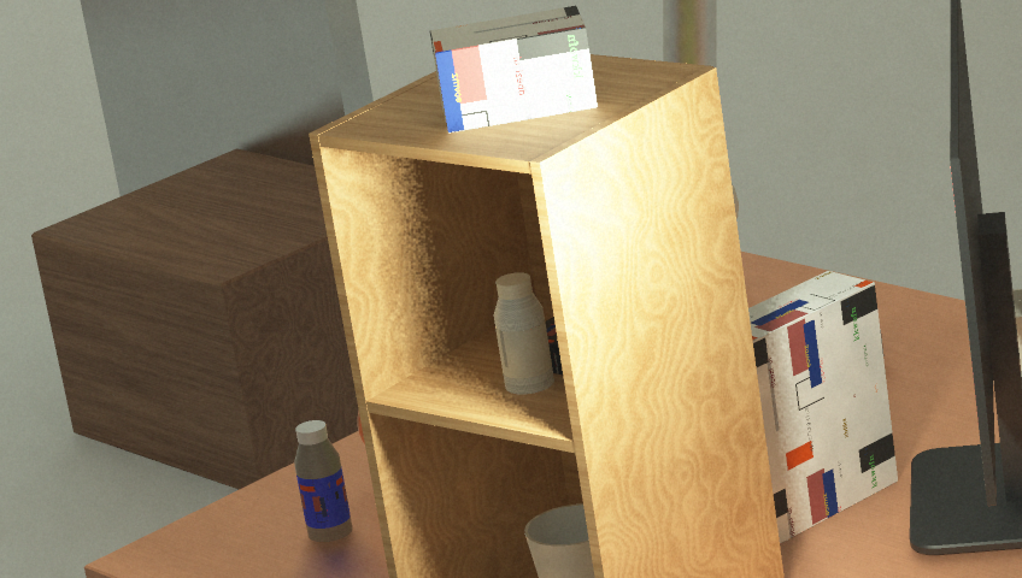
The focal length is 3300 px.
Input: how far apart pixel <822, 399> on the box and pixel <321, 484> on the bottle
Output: About 0.51 metres.
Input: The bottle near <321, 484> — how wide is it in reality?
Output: Somewhere near 0.05 metres.
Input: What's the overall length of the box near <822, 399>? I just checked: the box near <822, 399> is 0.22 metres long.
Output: It's 0.22 metres long.
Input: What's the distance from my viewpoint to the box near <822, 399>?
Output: 3.06 metres.
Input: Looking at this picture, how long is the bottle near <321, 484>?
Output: It's 0.12 metres long.
